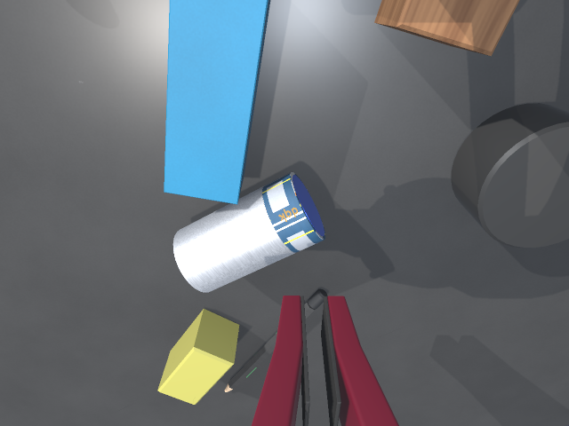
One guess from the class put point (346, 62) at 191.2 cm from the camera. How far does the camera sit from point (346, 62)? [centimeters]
14.2 cm
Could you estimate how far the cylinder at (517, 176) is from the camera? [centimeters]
13.5 cm
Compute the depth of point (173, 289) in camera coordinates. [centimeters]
20.2 cm
